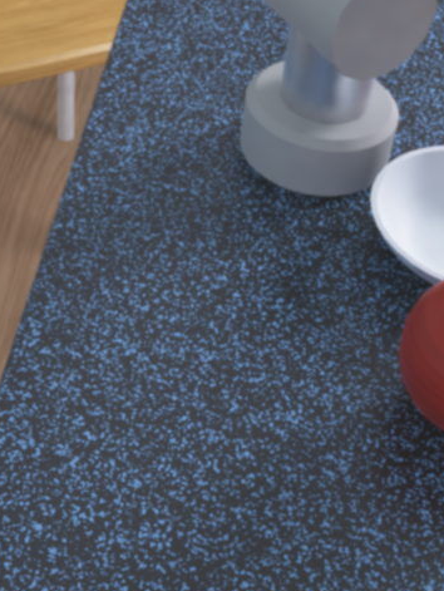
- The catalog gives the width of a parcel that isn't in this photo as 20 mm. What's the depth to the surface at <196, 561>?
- 403 mm
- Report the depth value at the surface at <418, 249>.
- 527 mm
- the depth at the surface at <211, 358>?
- 472 mm
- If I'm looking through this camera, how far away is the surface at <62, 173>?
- 1945 mm
